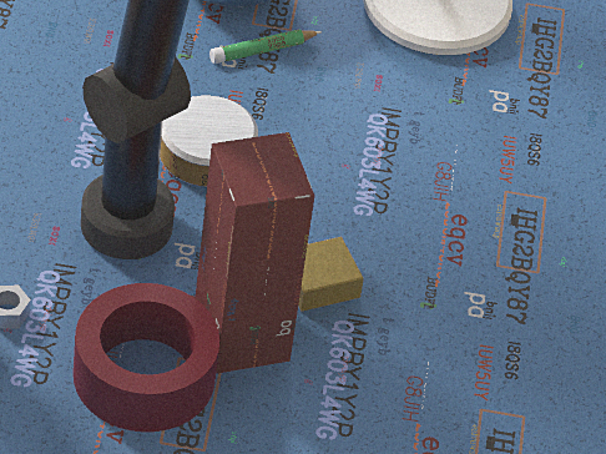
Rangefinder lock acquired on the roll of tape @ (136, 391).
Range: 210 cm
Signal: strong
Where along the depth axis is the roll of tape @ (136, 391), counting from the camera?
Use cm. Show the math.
Distance from the camera ≈ 210.0 cm (as stated)
So the depth is 210.0 cm.
